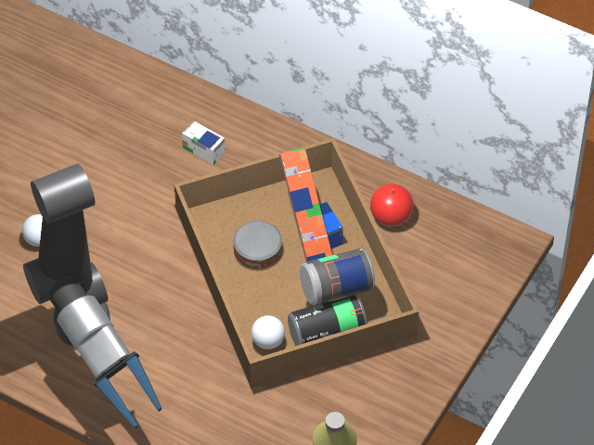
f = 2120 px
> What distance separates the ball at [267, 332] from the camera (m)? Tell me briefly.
The z-distance from the camera to the ball at [267, 332] is 3.54 meters.
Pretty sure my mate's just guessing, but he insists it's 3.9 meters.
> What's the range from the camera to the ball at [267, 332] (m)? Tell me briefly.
The ball at [267, 332] has a depth from the camera of 3.54 meters.
